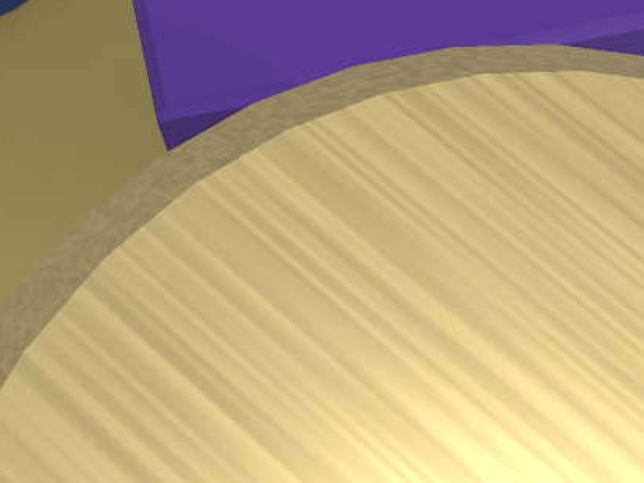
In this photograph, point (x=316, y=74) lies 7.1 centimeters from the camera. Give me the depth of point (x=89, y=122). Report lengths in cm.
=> 12.2
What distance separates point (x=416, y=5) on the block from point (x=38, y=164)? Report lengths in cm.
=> 6.9
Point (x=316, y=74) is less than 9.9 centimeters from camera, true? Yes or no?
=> yes
